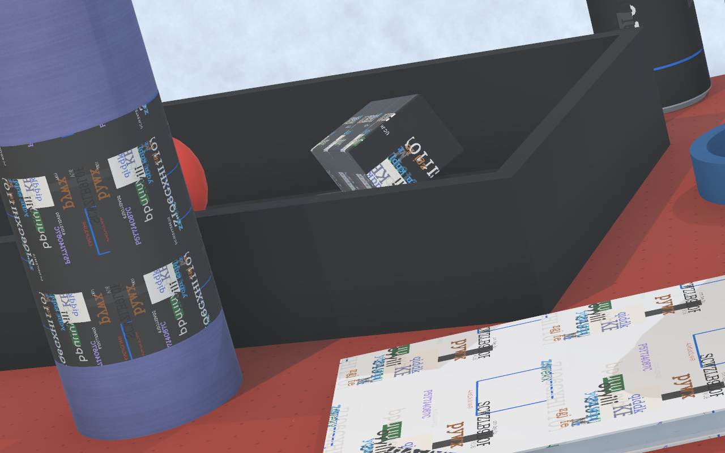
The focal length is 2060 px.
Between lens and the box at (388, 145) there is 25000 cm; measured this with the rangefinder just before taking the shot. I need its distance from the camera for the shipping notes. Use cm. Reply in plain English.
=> That 25000 cm doesn't fit this picture. I'd estimate 108.1 cm.
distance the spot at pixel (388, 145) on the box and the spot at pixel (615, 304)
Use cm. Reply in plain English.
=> Roughly 16.9 cm.
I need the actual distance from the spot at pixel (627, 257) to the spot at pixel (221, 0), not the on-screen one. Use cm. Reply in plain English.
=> It's about 299.2 cm.
